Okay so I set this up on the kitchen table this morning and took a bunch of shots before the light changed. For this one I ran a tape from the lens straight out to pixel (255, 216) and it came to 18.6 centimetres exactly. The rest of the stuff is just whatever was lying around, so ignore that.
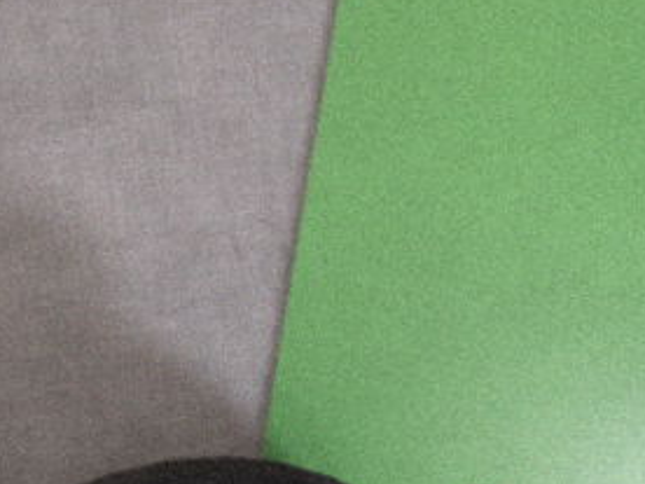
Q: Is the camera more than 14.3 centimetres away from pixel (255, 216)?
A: yes
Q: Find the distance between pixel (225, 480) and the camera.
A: 15.8 centimetres
